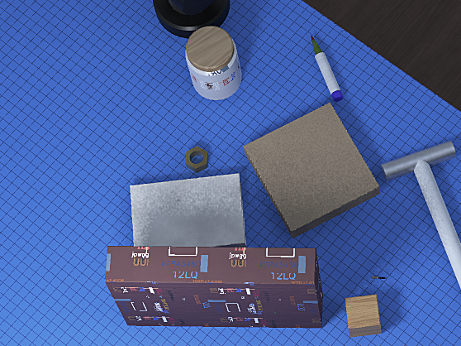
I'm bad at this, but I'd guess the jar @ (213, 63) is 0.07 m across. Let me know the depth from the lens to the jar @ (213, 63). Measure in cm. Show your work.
Real span ~ 7.3 cm
Opposite edges: (189, 68), (237, 57)
Span in the image = sqrt((237 - 189)**2 + (68 - 57)**2) = 49 px
Focal length ~ 1700 px
Depth = focal length * real span / span in the image = 1700 * 7.3 / 49 = 253.3 cm
